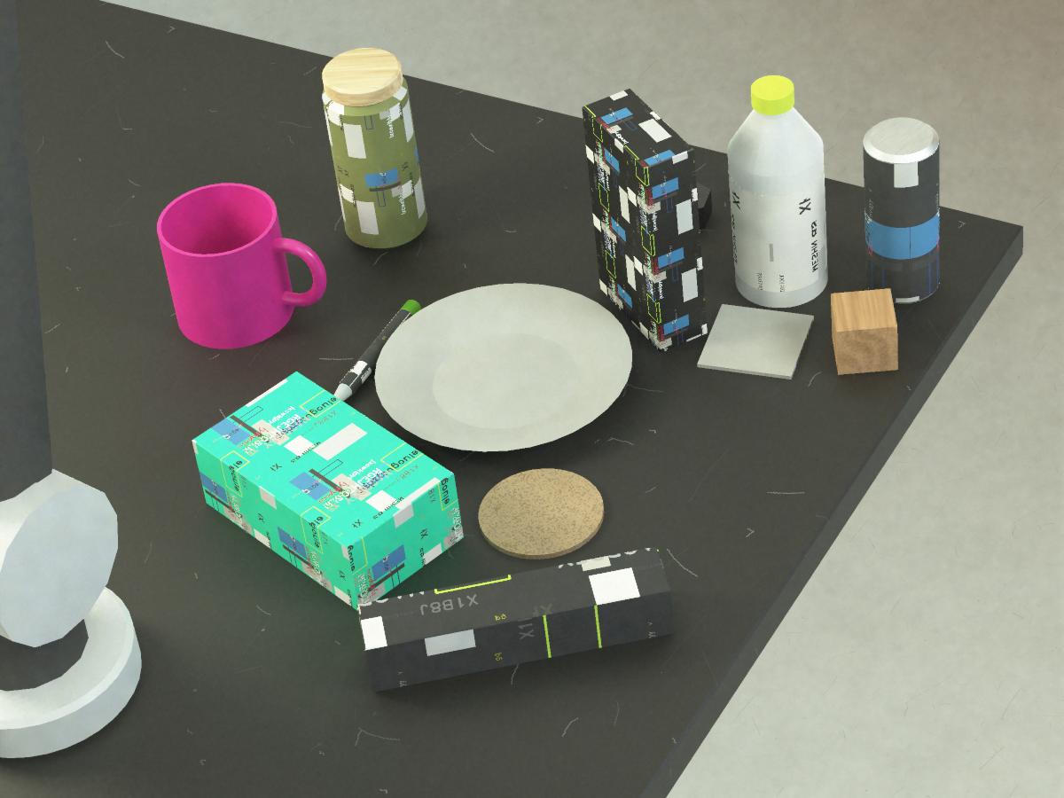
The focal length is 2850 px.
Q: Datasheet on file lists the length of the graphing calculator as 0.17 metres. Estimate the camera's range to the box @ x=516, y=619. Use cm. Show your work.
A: Physical size ≈ 19.8 cm
Edge pixels: (364, 648), (669, 588)
Size in the image = √((669 − 364)² + (648 − 588)²) = 311 px
Distance = focal length × physical size ÷ size in the image = 2850 × 19.8 ÷ 311 = 181.4 cm
